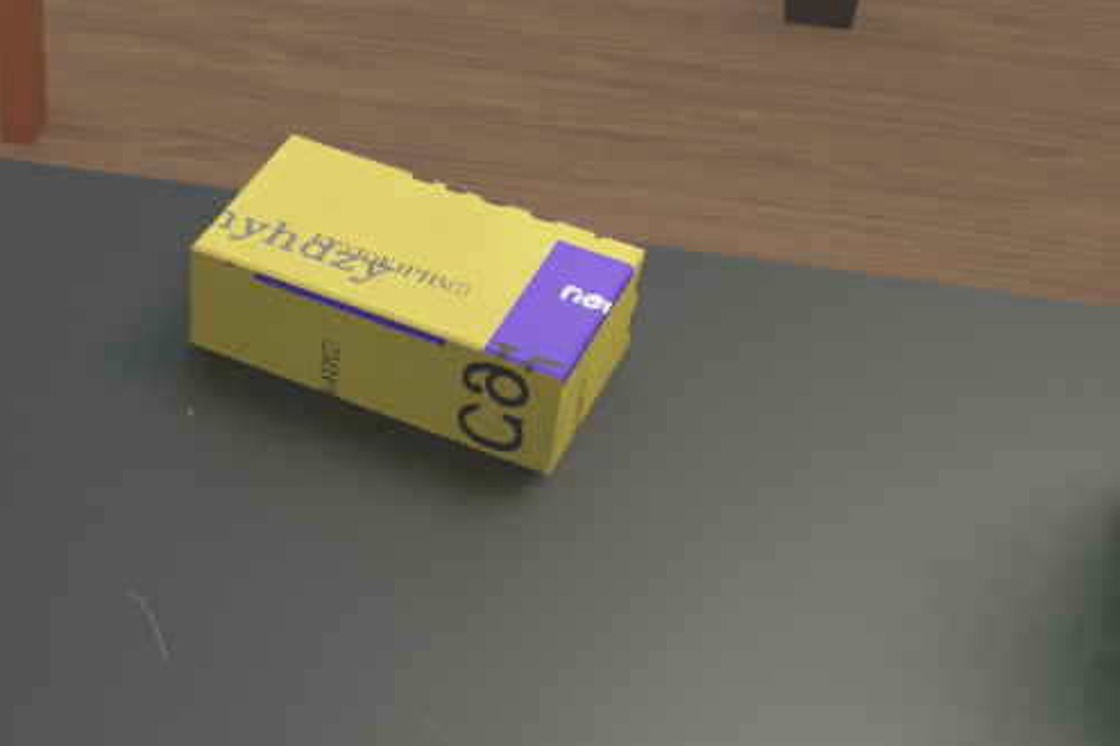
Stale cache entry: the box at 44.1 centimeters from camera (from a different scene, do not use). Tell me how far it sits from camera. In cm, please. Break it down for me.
True span: about 8.8 cm
Edge pixels: (214, 223), (613, 368)
Span in the image = sqrt((613 - 214)^2 + (368 - 223)^2) = 425 px
Focal length: about 2210 px
Distance = focal length * true span / span in the image = 2210 * 8.8 / 425 = 45.8 cm
